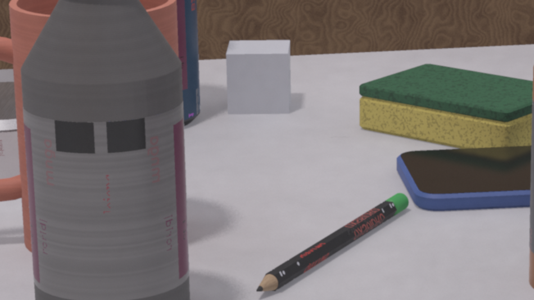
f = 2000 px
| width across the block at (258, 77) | 3 centimeters. |
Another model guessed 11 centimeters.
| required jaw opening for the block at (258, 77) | 3 centimeters. |
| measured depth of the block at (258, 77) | 108 centimeters. |
